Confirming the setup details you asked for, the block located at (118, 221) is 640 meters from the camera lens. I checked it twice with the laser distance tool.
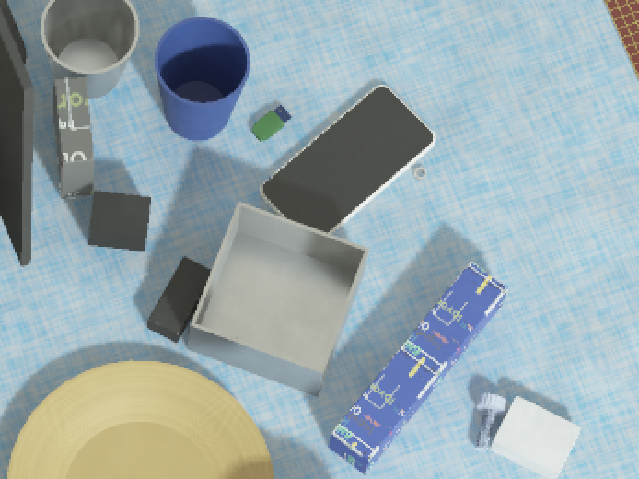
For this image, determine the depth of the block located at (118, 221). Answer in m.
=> About 3.59 meters, going by the photo. Is 640 meters a typo?
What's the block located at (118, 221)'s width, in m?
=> about 0.05 meters
